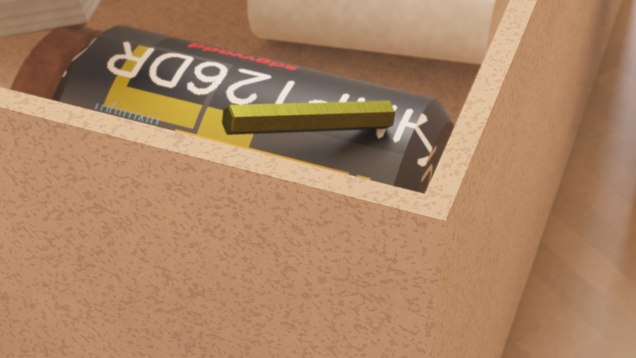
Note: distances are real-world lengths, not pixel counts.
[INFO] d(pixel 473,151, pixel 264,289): 5.5 centimeters.
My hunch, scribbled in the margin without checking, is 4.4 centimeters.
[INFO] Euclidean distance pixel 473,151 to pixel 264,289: 5.5 centimeters.
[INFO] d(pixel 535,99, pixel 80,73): 14.9 centimeters.
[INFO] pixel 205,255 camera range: 30.7 centimeters.
